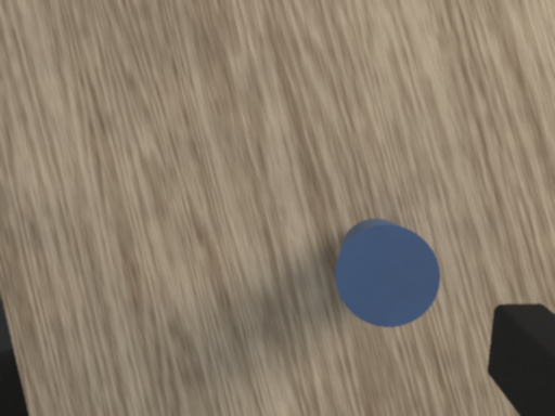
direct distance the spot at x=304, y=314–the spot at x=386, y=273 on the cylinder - 103 millimetres
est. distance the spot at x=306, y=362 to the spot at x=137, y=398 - 107 millimetres
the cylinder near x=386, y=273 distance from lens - 192 millimetres
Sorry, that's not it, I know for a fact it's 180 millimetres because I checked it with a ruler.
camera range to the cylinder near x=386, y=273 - 180 millimetres
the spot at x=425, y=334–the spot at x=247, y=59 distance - 176 millimetres
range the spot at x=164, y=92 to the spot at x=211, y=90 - 28 millimetres
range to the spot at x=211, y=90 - 273 millimetres
